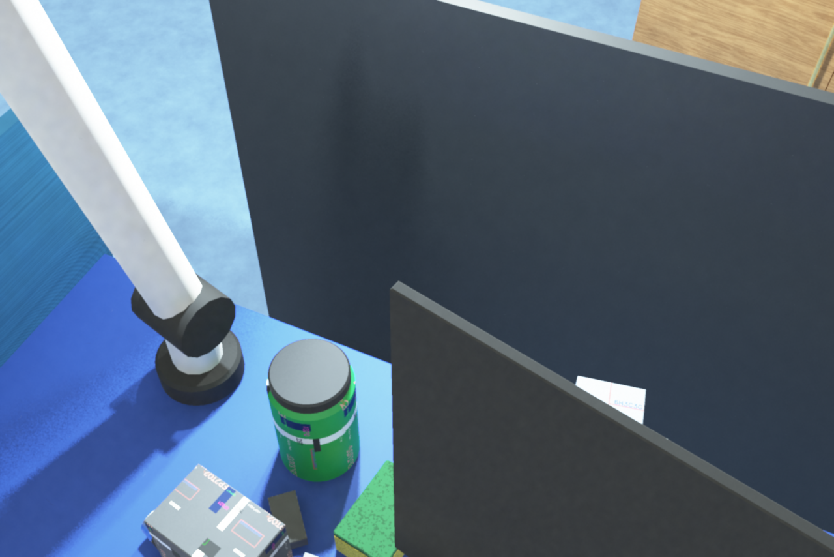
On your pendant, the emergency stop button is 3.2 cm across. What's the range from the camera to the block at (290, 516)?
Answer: 87.5 cm.
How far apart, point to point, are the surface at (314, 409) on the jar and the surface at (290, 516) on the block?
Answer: 13.5 cm.
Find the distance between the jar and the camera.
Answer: 81.1 cm.
